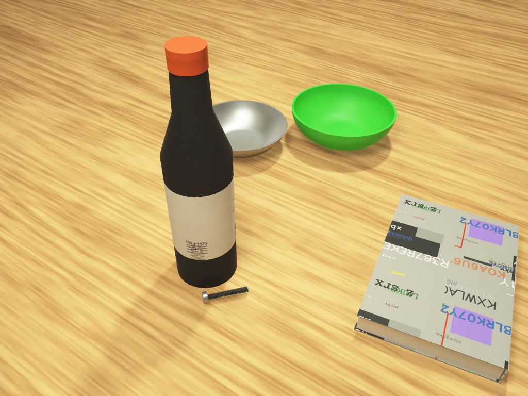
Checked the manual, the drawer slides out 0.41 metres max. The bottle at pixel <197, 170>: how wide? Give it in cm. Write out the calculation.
Distance from the camera ≈ 39.3 cm
Opposite edges: (161, 163), (232, 160)
Span in pixels = √((232 − 161)² + (163 − 160)²) = 71 px
Focal length ≈ 490 px
True span = distance from the camera × span in pixels / focal length = 39.3 × 71 / 490 = 5.7 cm
